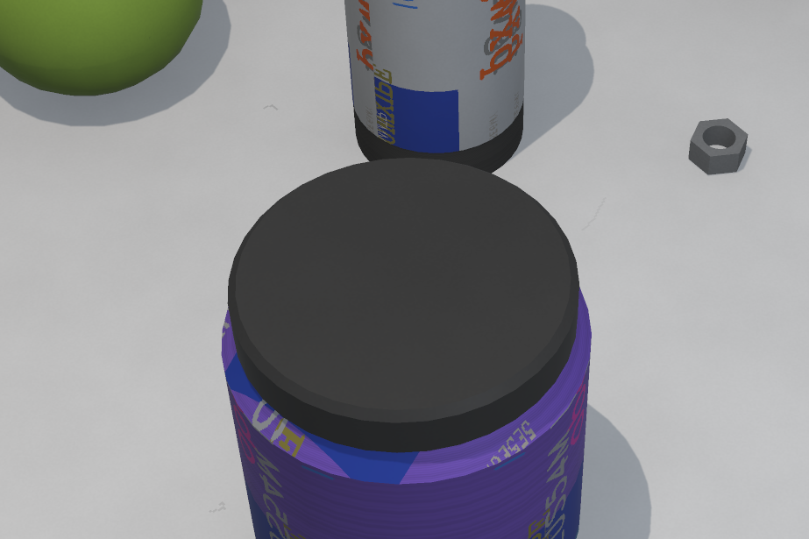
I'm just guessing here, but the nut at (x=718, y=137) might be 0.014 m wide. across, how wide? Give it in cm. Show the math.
Distance from the camera ≈ 56.8 cm
Edge pixels: (689, 143), (745, 149)
Size in pixels = √((745 - 689)² + (149 - 143)²) = 56 px
Focal length ≈ 1810 px
Actual size = distance from the camera × size in pixels / focal length = 56.8 × 56 / 1810 = 1.8 cm
